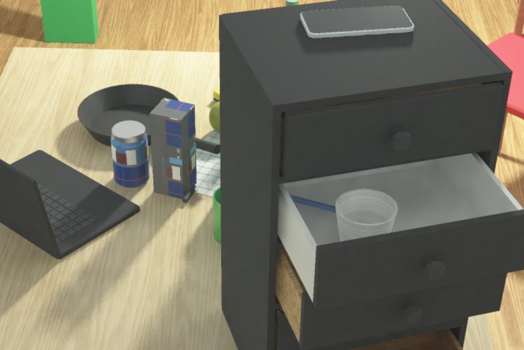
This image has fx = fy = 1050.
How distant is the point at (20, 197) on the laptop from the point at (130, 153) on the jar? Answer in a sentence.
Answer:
Measured in 3D, the distance from the point at (130, 153) on the jar to the point at (20, 197) on the laptop is 0.29 meters.
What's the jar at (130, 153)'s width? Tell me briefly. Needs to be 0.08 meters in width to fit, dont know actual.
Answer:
Edge to edge, the jar at (130, 153) spans 0.07 meters.
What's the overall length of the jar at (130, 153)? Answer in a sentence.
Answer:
The longest visible dimension of the jar at (130, 153) is 0.14 meters.
